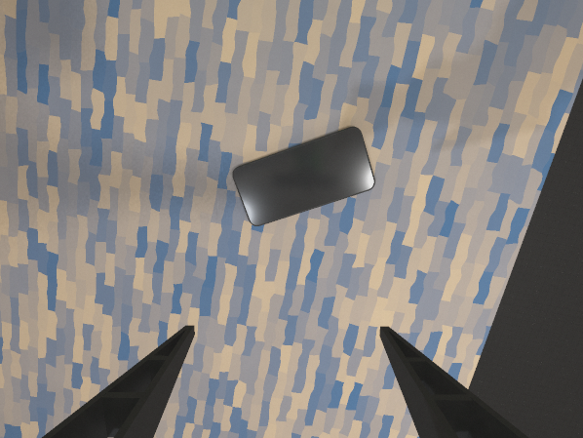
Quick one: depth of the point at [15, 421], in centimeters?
Its depth is about 47.6 centimeters.
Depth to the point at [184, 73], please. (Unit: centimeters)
Its depth is about 36.2 centimeters.
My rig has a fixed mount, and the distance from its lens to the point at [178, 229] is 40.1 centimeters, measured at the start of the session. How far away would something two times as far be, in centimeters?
That would be 80.2 centimeters.
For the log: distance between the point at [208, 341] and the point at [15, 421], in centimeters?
32.8 centimeters
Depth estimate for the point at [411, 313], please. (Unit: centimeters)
41.1 centimeters from the camera.
